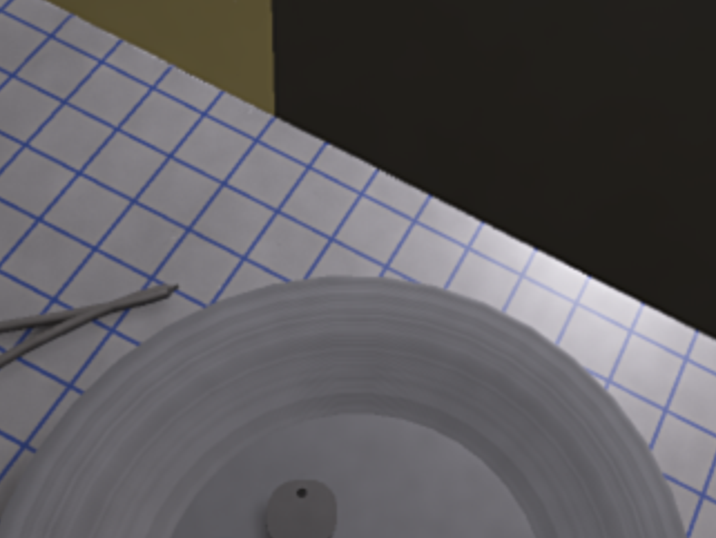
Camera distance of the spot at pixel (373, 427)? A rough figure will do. 41 centimeters
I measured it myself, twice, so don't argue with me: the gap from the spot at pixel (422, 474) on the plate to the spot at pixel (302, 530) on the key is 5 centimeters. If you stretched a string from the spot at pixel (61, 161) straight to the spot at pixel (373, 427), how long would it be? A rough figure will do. 18 centimeters
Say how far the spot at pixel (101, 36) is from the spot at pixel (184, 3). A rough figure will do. 108 centimeters
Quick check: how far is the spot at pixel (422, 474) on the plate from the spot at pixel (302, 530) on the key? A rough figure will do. 5 centimeters
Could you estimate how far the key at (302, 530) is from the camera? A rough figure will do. 36 centimeters
